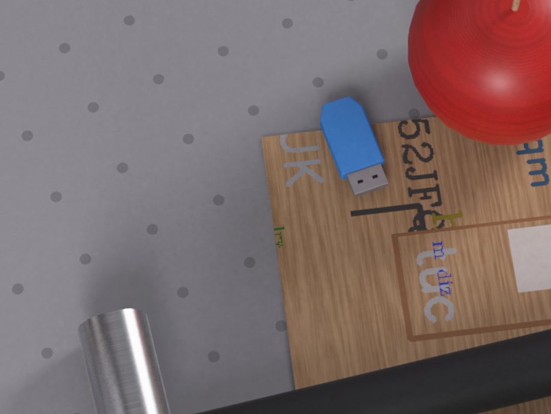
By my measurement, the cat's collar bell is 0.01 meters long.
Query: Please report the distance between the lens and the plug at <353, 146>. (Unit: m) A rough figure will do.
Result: About 0.9 meters
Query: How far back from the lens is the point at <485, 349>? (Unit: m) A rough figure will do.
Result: About 0.85 meters
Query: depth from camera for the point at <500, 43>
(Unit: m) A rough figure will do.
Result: About 0.85 meters
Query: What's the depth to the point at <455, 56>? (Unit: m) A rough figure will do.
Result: About 0.85 meters
